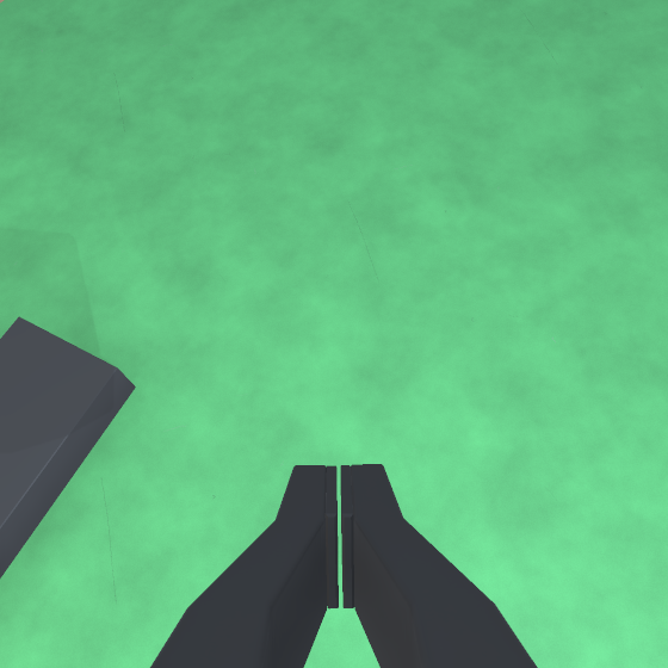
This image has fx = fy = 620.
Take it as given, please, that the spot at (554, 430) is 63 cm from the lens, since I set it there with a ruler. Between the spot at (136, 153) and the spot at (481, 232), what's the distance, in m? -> Straight line: 0.47 meters.
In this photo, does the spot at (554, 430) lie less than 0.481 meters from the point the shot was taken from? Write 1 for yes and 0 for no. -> 0
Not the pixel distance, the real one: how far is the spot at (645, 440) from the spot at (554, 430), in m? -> I get 0.089 meters.
